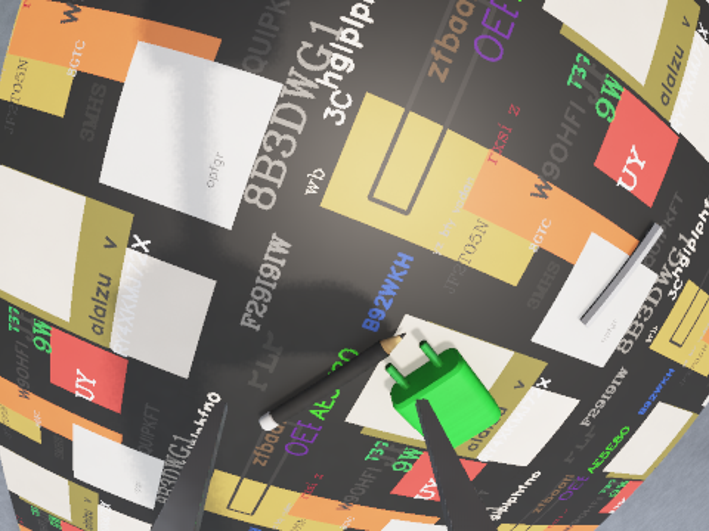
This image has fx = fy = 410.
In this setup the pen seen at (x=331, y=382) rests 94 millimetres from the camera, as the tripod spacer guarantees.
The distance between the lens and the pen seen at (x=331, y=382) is 94 millimetres.
